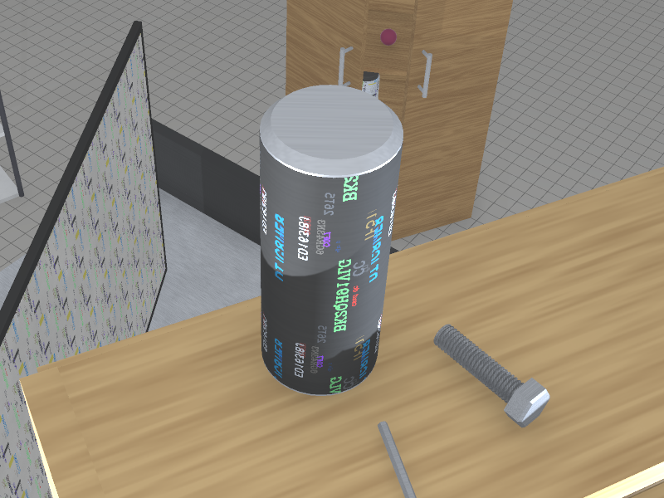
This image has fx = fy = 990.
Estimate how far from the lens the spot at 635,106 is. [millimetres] 3179 mm
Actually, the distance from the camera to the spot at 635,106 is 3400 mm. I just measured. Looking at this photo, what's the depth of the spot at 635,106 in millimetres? 3400 mm
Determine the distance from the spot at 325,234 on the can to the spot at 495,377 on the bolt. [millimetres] 127 mm
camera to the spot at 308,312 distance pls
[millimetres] 424 mm
